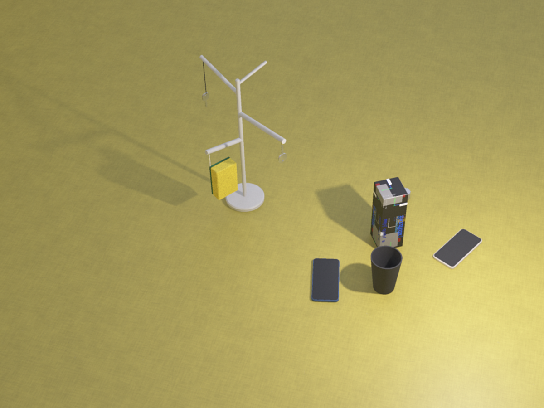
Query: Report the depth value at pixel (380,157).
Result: approximately 2.69 m
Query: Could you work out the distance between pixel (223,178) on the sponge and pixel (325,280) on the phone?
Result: approximately 0.39 m
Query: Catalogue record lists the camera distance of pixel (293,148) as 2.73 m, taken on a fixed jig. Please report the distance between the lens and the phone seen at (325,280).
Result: approximately 2.34 m
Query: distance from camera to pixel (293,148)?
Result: 2.73 m
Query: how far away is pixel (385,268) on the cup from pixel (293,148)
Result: approximately 0.64 m
